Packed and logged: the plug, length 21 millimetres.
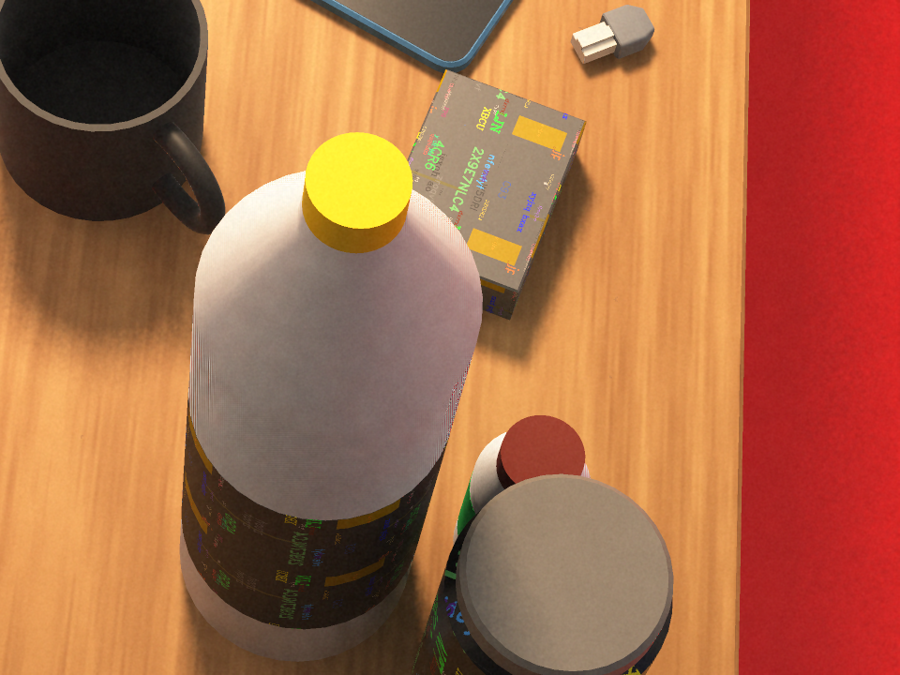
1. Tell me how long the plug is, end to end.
21 millimetres
